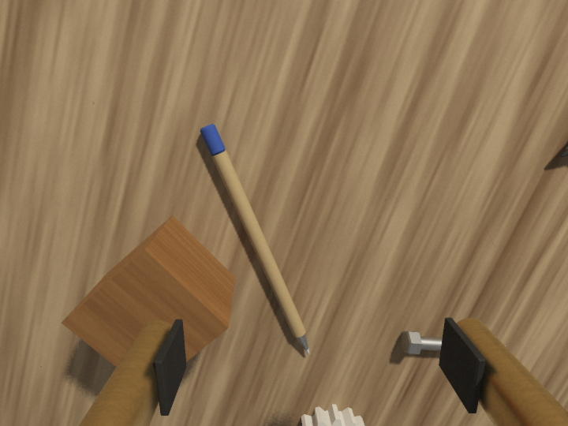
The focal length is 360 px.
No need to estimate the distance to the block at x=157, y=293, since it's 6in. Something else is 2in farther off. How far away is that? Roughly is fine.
8in

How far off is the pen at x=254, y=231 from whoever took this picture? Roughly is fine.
8in

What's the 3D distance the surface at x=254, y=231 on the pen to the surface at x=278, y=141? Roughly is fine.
2in

